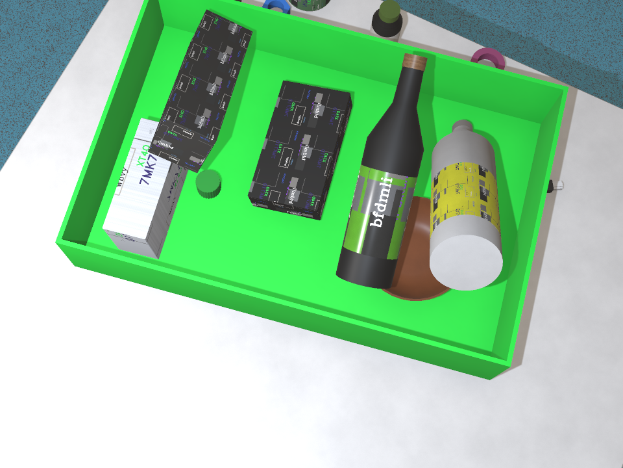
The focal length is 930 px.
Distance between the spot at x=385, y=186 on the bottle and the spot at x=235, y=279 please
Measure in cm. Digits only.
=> 26.7
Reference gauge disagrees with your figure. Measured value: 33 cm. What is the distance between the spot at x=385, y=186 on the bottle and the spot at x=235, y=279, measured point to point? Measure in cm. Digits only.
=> 33
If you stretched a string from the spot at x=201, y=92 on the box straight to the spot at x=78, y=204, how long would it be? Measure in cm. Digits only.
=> 27.2
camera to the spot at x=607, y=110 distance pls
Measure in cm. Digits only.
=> 174.6
